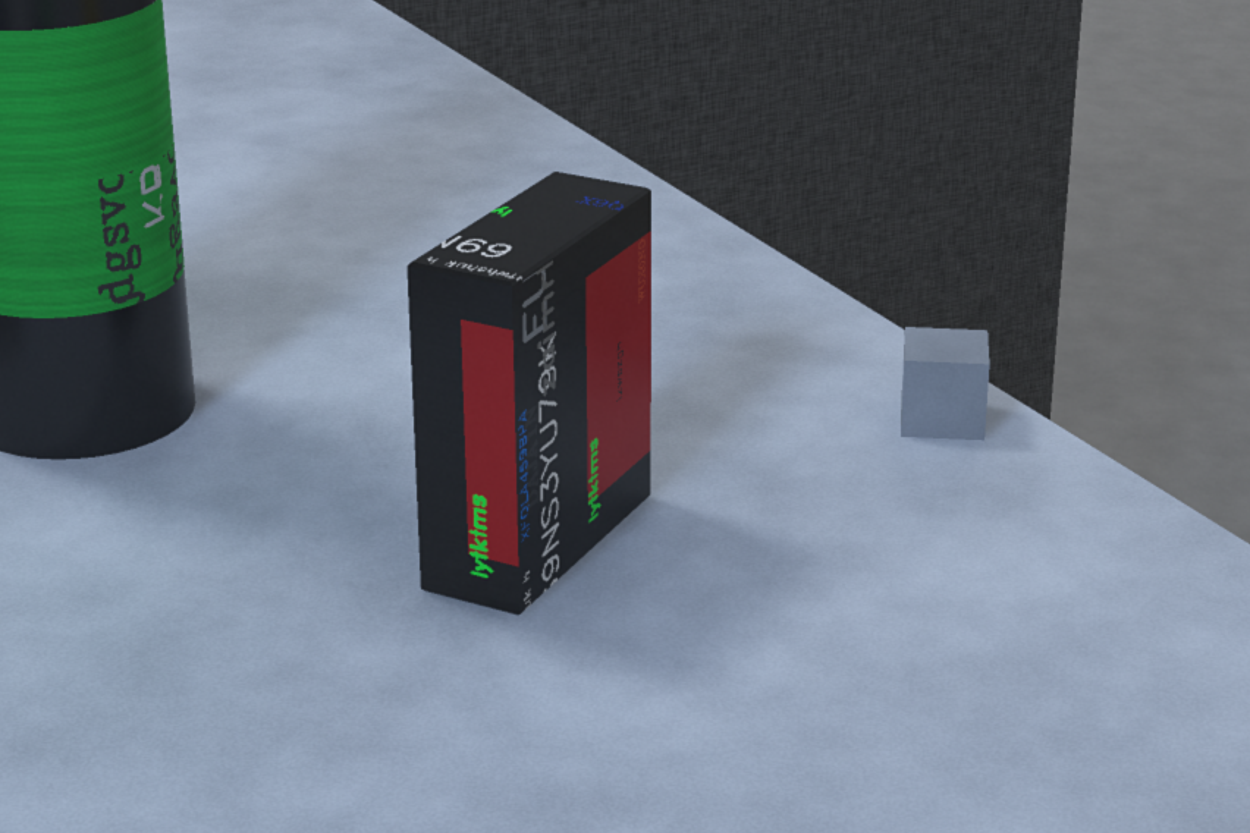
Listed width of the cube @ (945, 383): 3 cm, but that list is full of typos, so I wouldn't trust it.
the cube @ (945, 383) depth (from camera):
65 cm
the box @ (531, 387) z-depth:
55 cm
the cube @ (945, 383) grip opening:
2 cm
